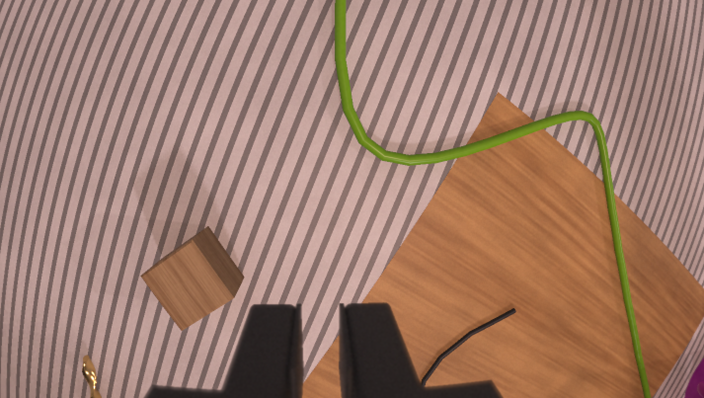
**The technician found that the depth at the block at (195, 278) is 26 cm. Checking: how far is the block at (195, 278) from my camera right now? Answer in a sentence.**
You said it's 26 cm.

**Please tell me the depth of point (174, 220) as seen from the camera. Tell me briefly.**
Depth: 30 cm.

